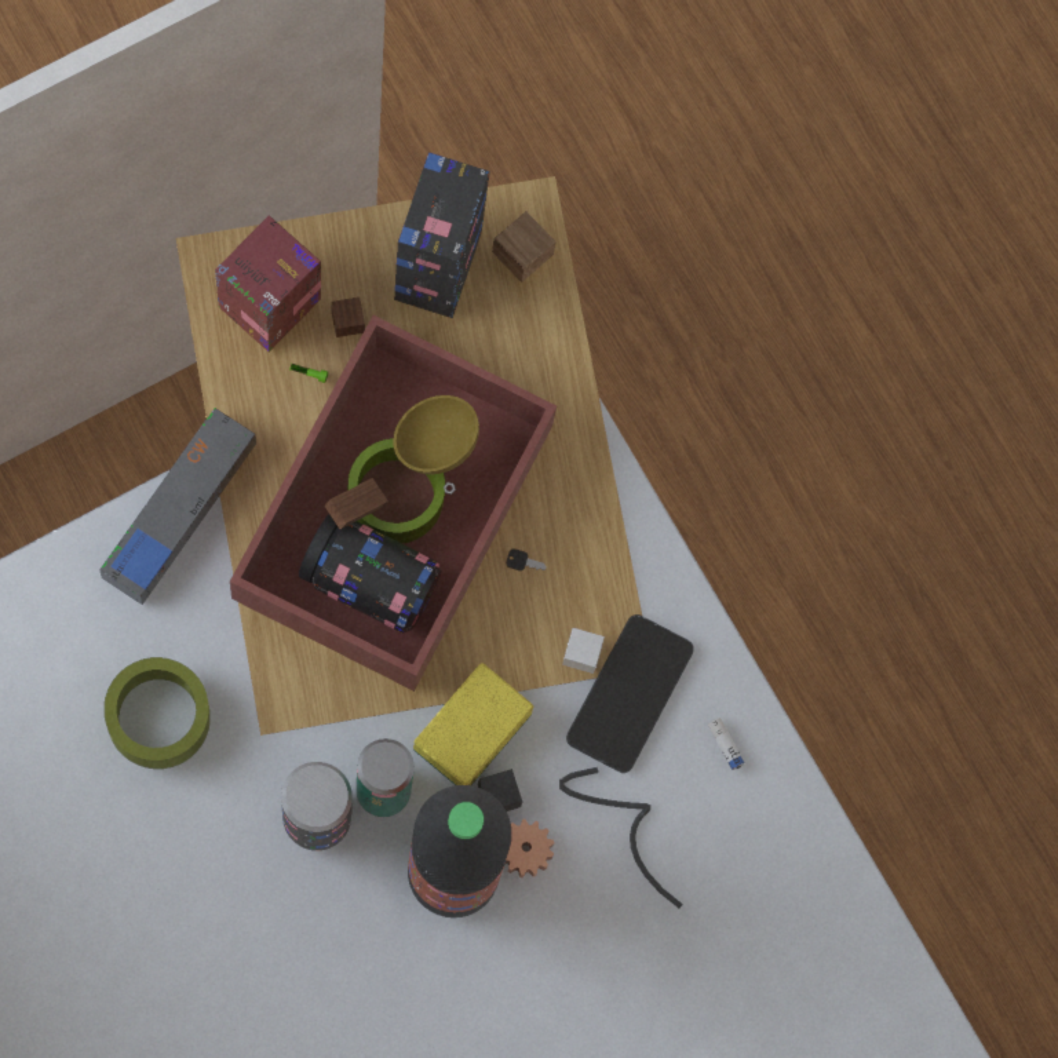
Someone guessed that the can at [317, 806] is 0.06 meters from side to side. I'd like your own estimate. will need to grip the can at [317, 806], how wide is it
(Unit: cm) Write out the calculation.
Depth ~ 323.3 cm
Edges: (281, 806), (351, 806)
Size in pixels = 351 - 281 = 70 px
Focal length ~ 3490 px
True size = depth * size in pixels / focal length = 323.3 * 70 / 3490 = 6.5 cm
